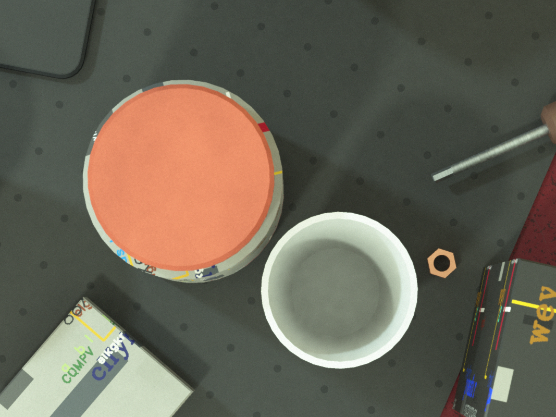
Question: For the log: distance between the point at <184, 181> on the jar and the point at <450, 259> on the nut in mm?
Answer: From the point at <184, 181> on the jar to the point at <450, 259> on the nut it is 187 mm.

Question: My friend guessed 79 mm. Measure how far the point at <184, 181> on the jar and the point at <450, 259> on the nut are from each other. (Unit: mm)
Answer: Between the point at <184, 181> on the jar and the point at <450, 259> on the nut, the distance is 187 mm.

